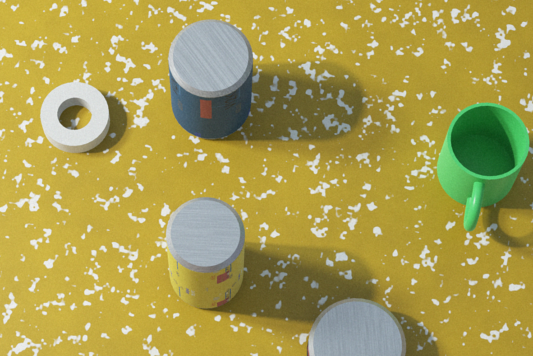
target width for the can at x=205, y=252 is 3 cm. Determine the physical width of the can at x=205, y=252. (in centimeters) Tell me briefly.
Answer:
Something like 6 cm.
